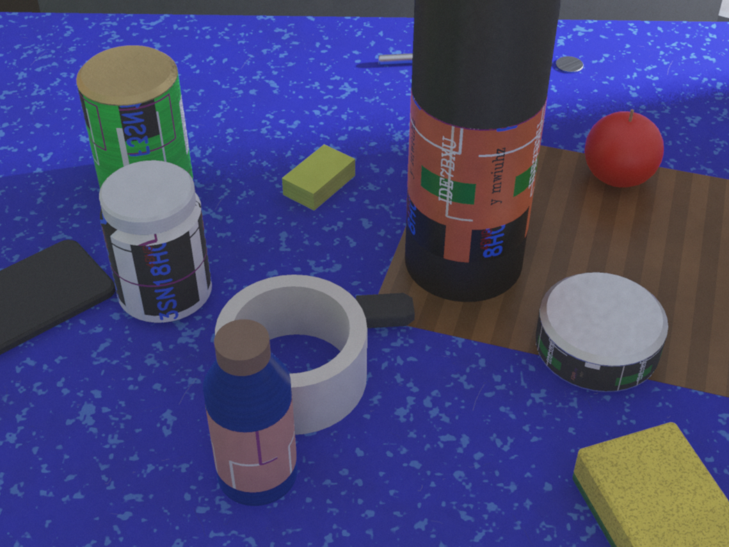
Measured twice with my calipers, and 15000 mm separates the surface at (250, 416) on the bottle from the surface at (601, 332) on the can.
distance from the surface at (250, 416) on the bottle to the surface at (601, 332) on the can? 15000 mm can't be right. It looks like about 250 mm.
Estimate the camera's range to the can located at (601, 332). about 714 mm
